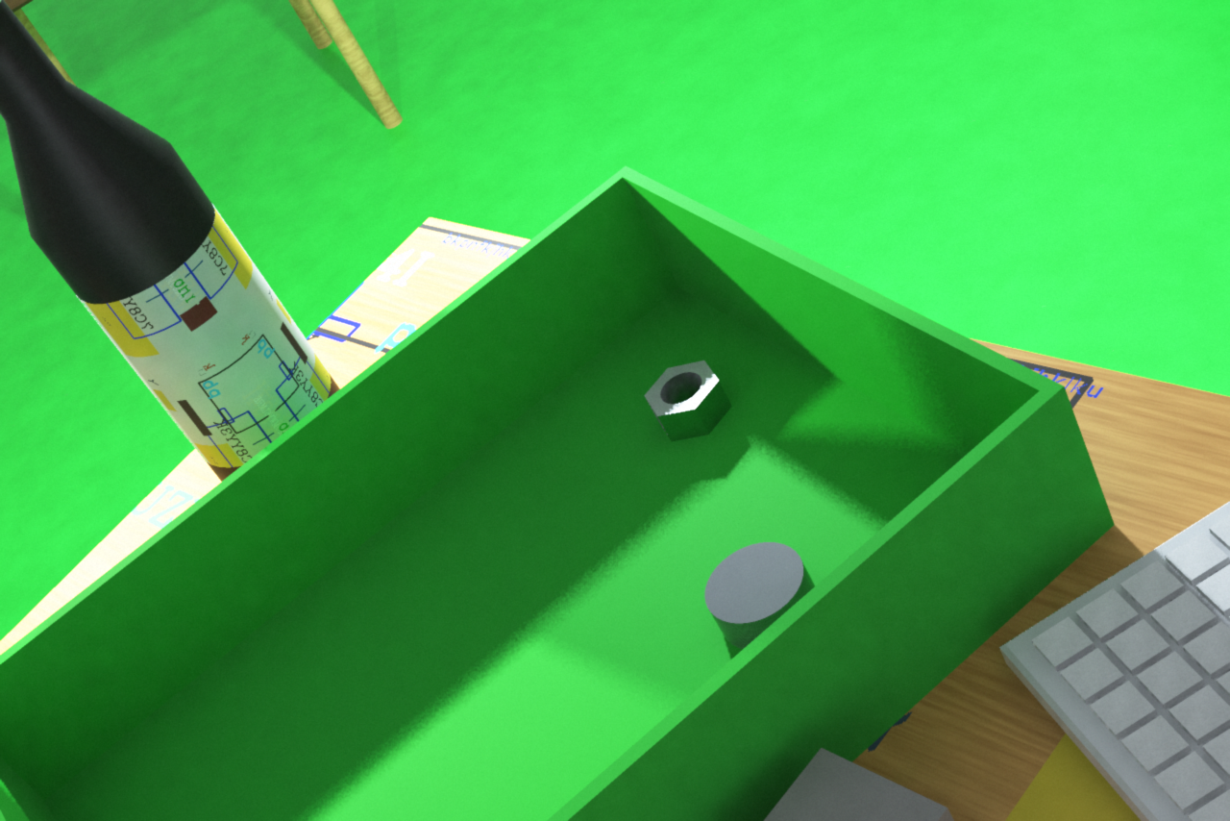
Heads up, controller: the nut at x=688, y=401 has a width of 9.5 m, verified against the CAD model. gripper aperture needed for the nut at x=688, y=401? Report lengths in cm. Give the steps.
9.5 m can't be right, so I'll go by the picture.
Distance from the camera ≈ 84.3 cm
Edges: (658, 418), (718, 383)
Size in the image = √((718 − 658)² + (418 − 383)²) = 69 px
Focal length ≈ 1870 px
Real size = distance from the camera × size in the image ÷ focal length = 84.3 × 69 ÷ 1870 = 3.1 cm
